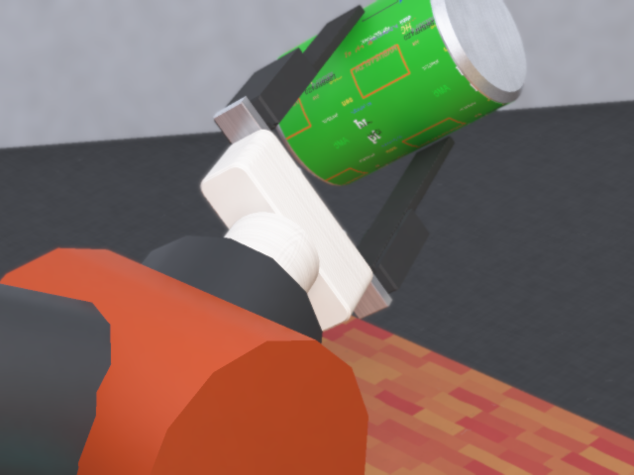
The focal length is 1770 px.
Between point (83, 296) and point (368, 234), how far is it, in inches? 9
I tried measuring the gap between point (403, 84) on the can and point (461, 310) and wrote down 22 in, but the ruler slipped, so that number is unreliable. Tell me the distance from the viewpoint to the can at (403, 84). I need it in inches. 33
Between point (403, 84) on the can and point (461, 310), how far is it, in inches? 66
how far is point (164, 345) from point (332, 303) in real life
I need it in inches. 6
